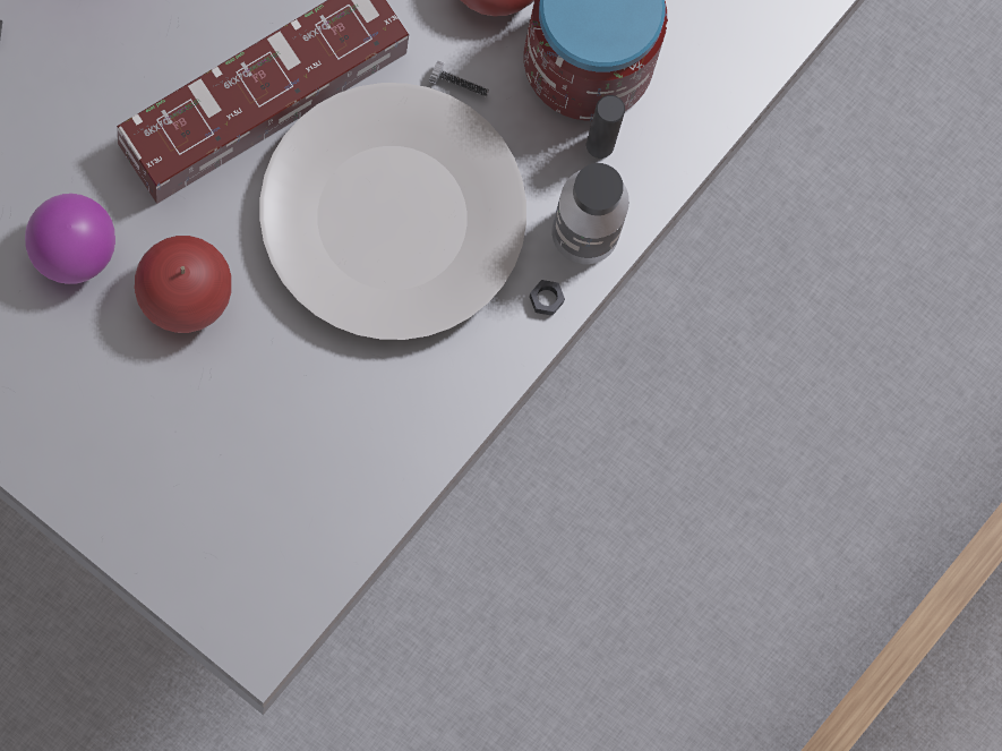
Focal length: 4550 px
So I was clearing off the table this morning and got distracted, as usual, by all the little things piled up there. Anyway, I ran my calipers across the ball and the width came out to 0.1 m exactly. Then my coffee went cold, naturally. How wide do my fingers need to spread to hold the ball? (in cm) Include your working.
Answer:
True size ≈ 10.0 cm, as given
Answer: 10.0 cm
